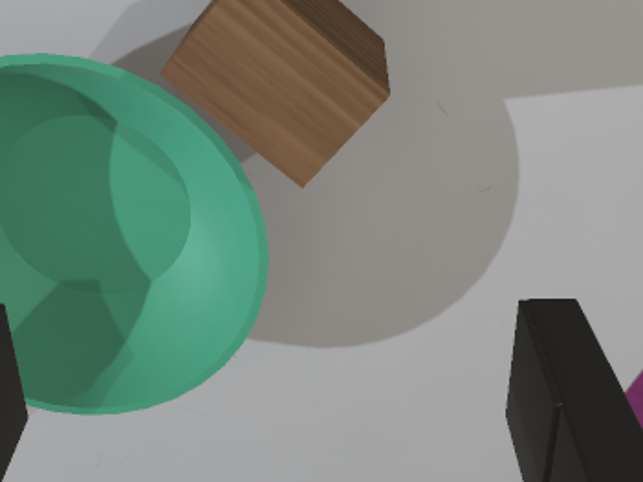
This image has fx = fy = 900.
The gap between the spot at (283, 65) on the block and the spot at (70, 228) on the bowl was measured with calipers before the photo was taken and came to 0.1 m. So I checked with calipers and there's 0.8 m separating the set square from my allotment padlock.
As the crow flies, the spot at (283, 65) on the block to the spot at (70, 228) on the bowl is 0.1 m.
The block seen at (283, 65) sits 0.19 m from the camera.
